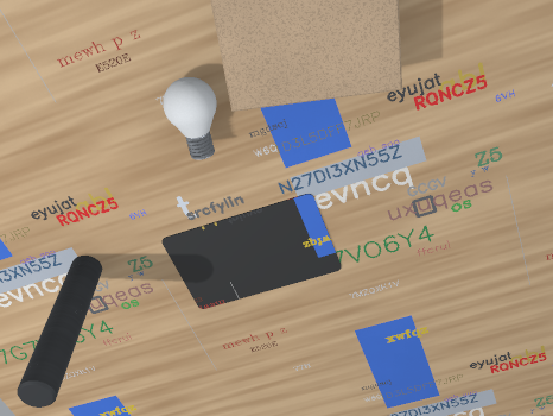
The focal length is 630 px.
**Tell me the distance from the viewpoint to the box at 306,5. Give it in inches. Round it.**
10 inches

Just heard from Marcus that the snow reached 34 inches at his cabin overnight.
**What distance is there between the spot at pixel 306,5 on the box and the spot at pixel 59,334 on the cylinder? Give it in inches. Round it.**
7 inches

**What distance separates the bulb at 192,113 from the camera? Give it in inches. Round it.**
11 inches

